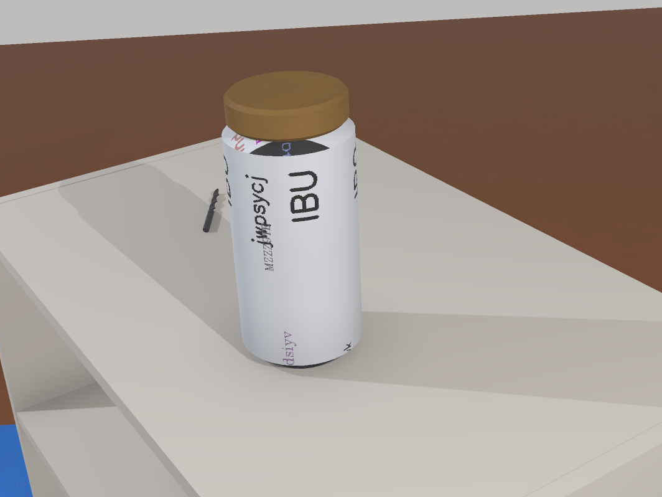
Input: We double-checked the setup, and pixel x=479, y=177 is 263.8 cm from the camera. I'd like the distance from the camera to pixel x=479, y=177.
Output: 263.8 cm
